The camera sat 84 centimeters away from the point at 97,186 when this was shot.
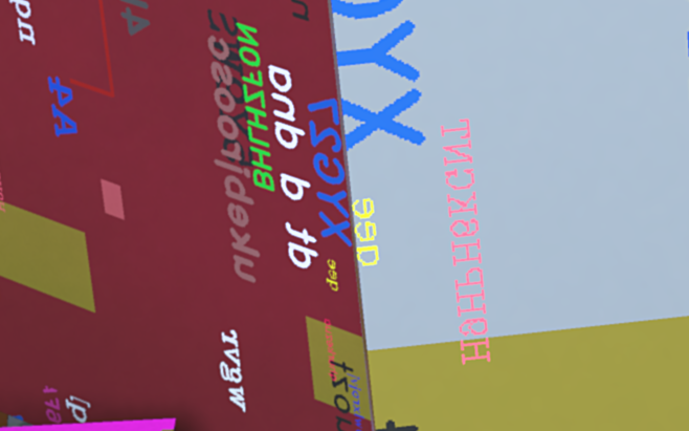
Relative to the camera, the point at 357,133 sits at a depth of 64.3 centimeters.
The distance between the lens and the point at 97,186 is 84 centimeters.
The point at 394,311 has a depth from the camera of 65.8 centimeters.
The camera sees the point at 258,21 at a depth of 78.7 centimeters.
